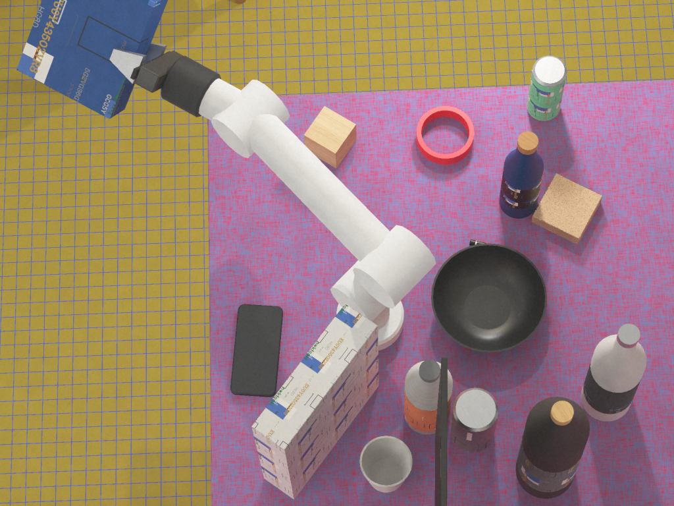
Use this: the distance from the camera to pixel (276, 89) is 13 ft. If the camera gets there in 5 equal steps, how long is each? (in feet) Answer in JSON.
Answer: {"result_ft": 2.6}
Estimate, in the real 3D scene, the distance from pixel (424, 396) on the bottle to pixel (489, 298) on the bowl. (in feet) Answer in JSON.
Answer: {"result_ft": 0.9}
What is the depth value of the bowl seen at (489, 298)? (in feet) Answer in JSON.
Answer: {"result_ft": 9.9}
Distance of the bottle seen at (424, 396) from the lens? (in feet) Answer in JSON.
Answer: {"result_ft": 9.2}
